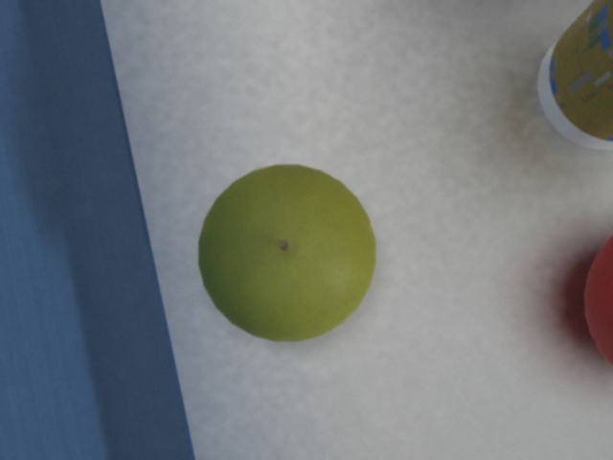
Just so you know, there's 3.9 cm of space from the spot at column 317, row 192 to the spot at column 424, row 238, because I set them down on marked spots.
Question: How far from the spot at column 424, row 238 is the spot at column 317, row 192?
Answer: 3.9 cm

